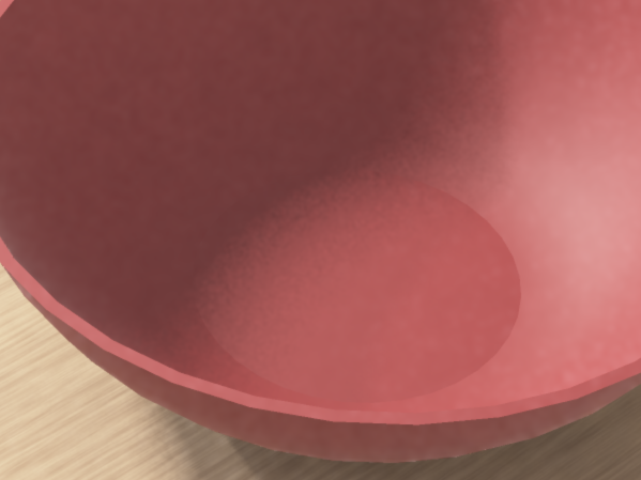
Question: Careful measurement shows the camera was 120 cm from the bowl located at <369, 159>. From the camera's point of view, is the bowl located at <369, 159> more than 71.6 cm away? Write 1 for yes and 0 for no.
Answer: 1

